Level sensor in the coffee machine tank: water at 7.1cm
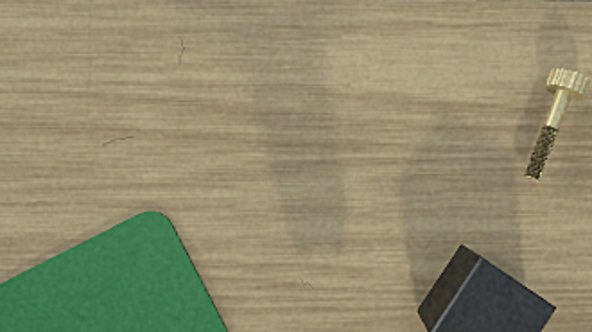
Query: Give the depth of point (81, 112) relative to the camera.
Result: Around 19.7cm.
